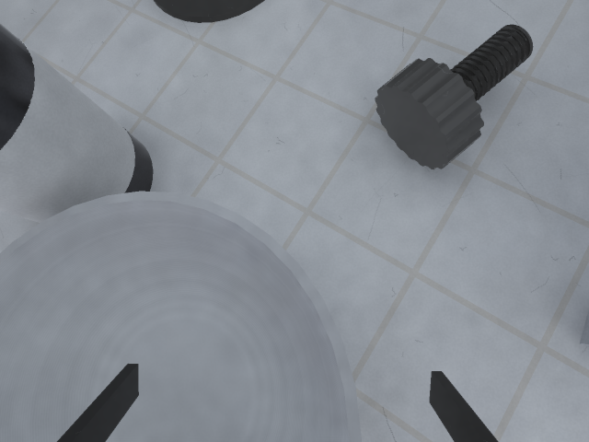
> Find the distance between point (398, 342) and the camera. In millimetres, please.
roughly 135 mm
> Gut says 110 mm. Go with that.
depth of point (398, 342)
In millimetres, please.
roughly 135 mm
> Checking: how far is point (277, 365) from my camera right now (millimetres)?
roughly 131 mm
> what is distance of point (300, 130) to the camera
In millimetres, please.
roughly 165 mm
